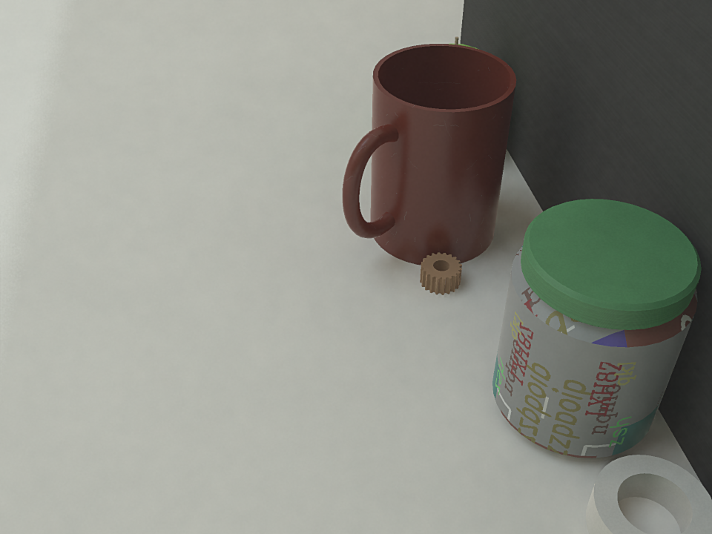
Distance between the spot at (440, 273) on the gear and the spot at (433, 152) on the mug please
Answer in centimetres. 7.5 cm
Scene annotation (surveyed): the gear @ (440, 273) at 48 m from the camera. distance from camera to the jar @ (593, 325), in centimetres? 33.9 cm
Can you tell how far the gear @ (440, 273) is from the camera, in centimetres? 48 m can't be right. It looks like about 47.9 cm.
